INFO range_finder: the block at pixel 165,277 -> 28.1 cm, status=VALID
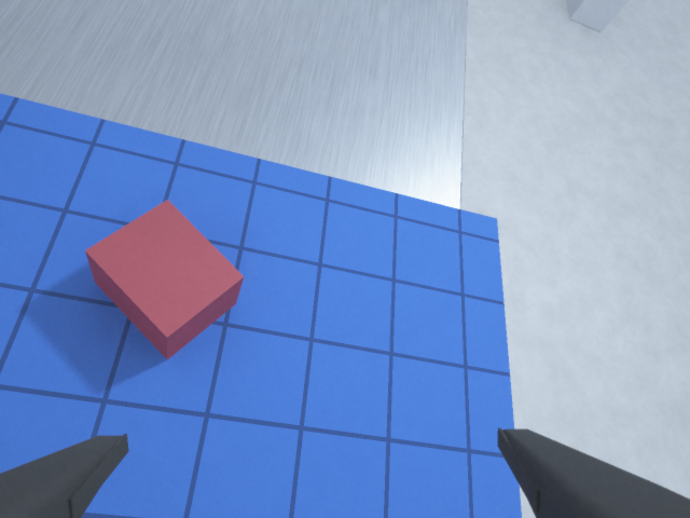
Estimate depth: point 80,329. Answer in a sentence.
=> It's 29.6 cm away.
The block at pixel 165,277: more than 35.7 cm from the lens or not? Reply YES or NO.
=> NO
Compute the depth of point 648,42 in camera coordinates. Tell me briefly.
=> Depth: 241.6 cm.
